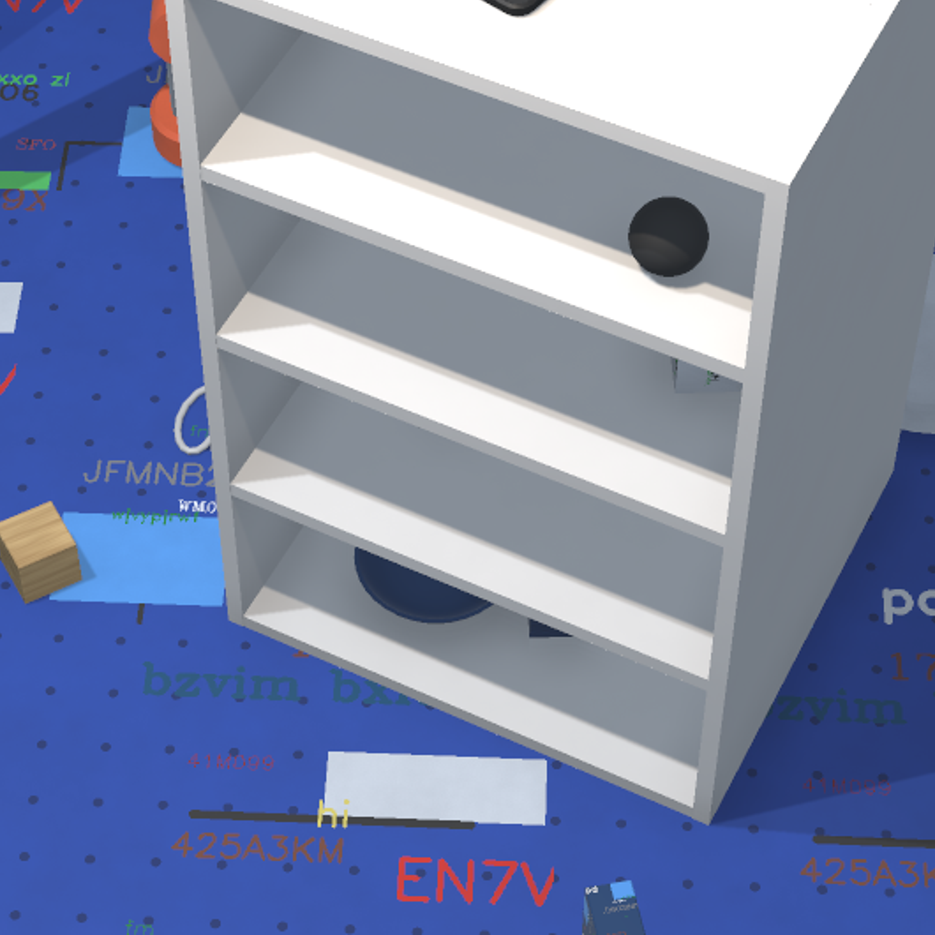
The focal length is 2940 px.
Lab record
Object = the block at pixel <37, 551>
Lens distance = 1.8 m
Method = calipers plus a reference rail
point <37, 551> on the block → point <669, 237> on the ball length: 0.55 m
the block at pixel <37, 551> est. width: 0.04 m
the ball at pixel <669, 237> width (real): 0.04 m
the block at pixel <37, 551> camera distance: 1.8 m
